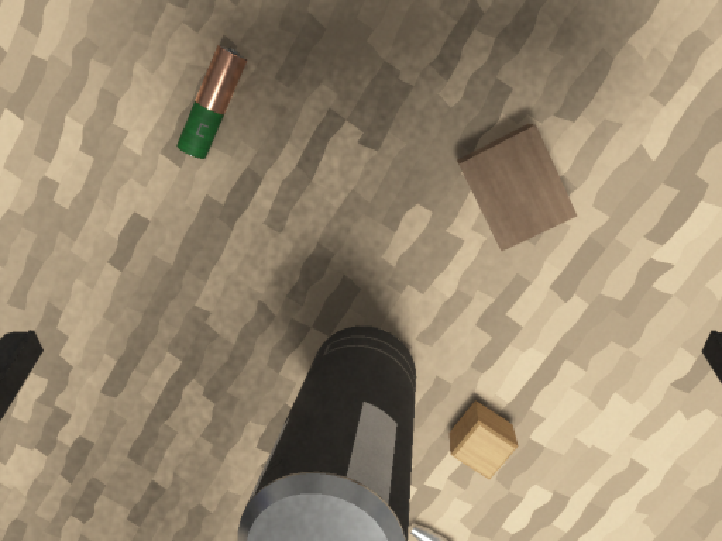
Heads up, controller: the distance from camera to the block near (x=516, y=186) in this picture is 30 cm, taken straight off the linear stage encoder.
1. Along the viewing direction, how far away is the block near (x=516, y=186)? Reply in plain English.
That's 30 cm.
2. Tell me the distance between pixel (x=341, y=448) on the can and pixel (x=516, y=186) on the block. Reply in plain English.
It comes to 15.8 cm.
